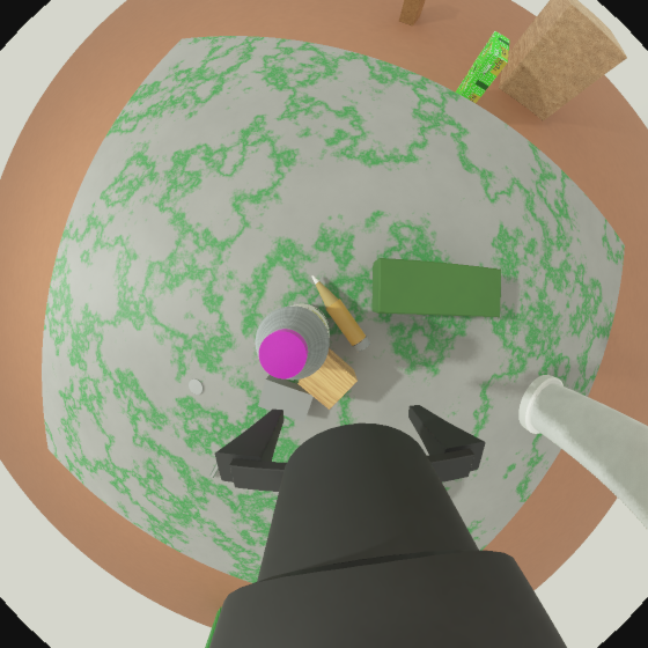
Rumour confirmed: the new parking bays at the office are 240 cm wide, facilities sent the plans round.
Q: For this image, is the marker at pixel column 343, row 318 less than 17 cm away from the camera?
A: No
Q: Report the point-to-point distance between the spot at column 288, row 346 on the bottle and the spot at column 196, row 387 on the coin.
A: My estimate is 20.8 cm.
